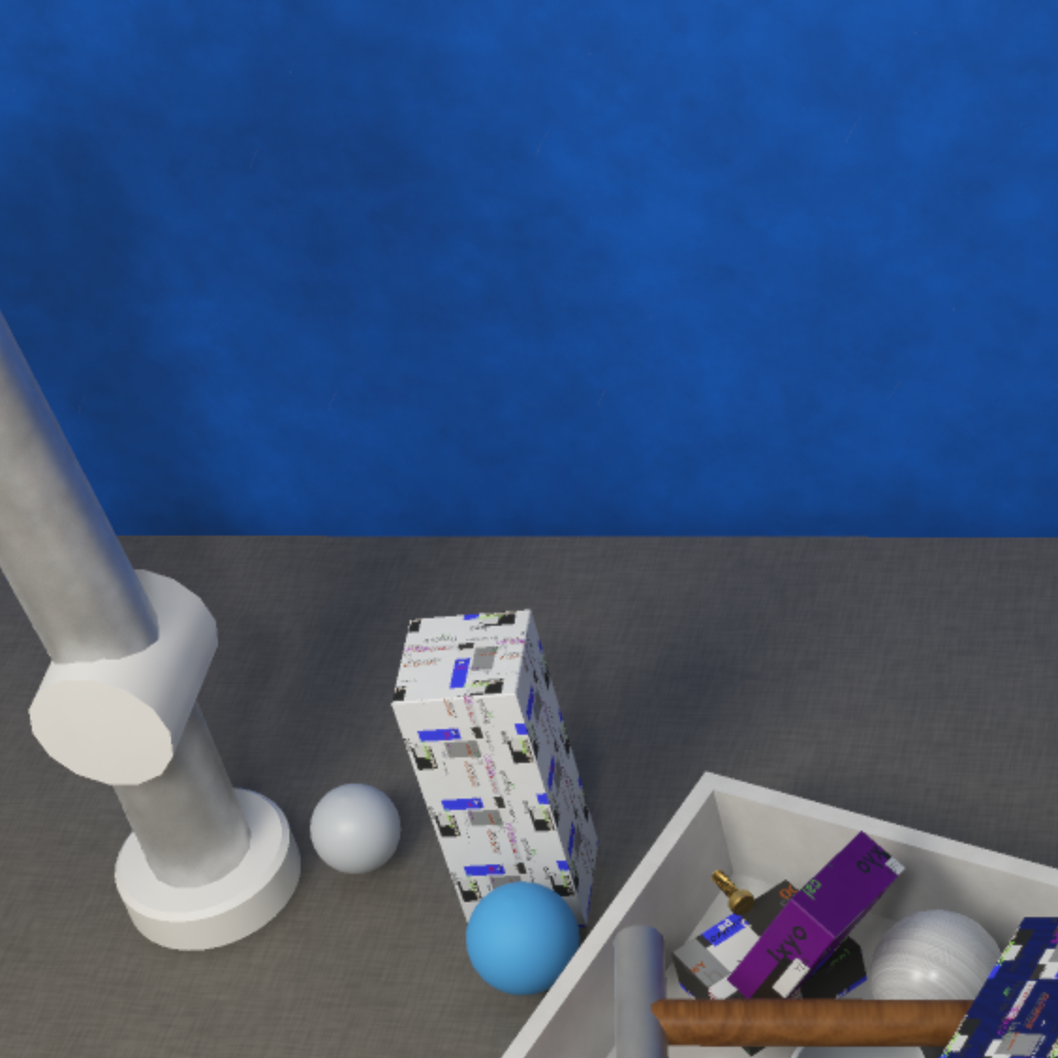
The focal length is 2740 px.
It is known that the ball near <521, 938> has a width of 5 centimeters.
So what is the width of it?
Edge to edge, the ball near <521, 938> spans 5 centimeters.
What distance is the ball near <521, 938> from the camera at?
In camera coordinates, the ball near <521, 938> has a depth of 125 centimeters.
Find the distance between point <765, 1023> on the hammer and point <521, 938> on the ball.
The Euclidean distance from point <765, 1023> on the hammer to point <521, 938> on the ball measures 16 centimeters.
